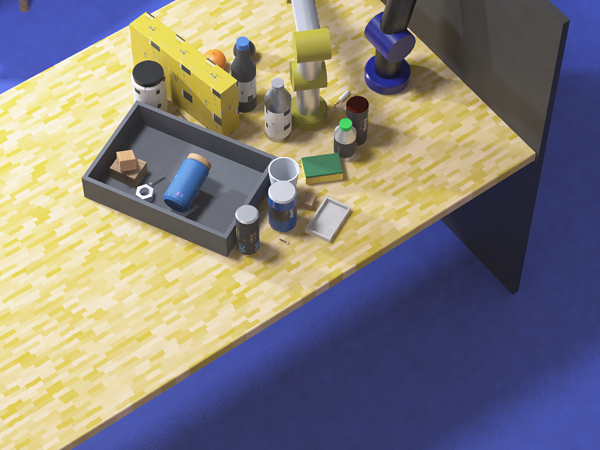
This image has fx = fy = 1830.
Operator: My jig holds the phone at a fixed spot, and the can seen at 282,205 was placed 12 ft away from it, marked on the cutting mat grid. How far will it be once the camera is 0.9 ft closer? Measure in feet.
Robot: 11.1 ft
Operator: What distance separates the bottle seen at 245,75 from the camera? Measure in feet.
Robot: 12.5 ft
